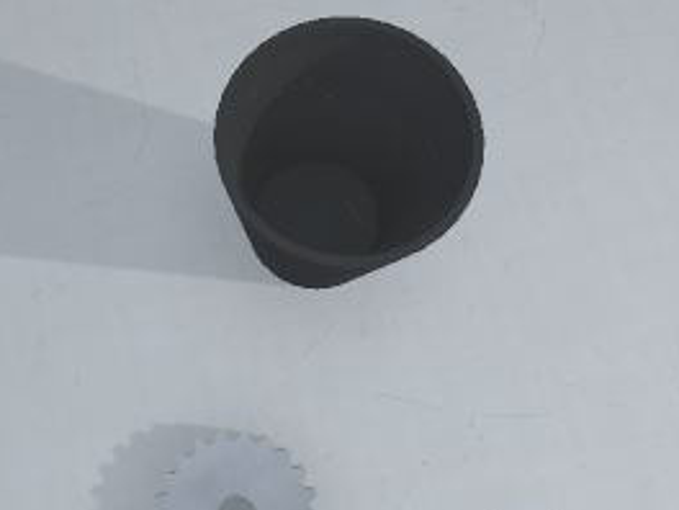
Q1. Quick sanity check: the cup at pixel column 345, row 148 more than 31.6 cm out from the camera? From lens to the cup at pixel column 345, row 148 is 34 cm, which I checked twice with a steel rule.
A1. Yes.

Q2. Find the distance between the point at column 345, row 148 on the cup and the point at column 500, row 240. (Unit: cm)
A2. 8.8 cm.

